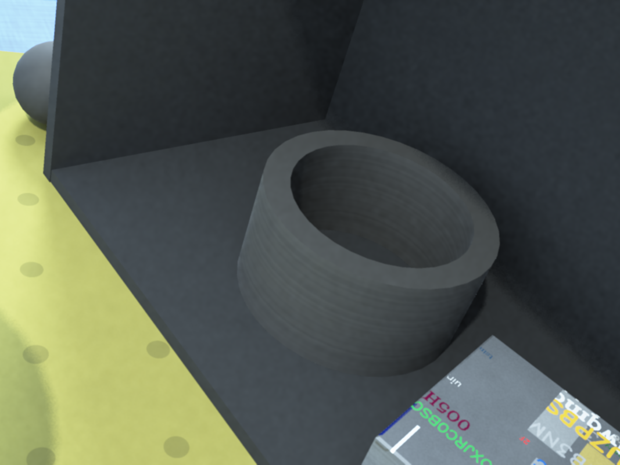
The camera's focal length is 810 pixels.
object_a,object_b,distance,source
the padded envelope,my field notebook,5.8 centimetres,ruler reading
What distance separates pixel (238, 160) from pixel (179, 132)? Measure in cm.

The vector from pixel (238, 160) to pixel (179, 132) has a length of 3.1 centimetres.

